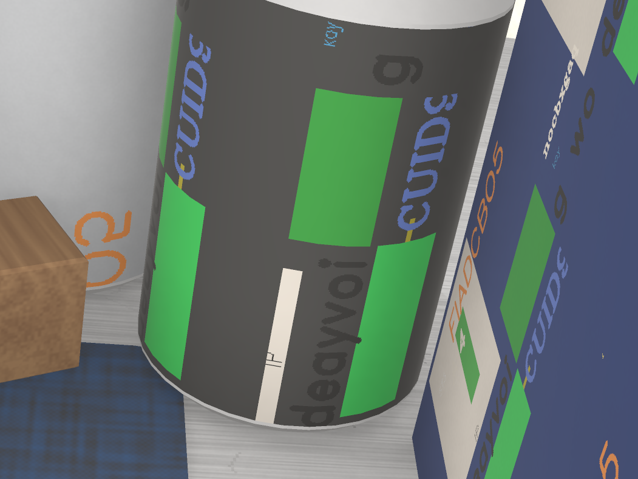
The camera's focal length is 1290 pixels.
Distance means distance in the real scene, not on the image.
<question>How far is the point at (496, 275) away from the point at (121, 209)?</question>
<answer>11.7 centimeters.</answer>
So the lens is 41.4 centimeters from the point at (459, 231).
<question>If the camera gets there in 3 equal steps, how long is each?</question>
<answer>13.8 centimeters.</answer>
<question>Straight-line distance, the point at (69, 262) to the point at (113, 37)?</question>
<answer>5.5 centimeters.</answer>
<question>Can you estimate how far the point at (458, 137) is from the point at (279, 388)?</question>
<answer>7.1 centimeters.</answer>
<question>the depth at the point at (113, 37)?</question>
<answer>30.6 centimeters.</answer>
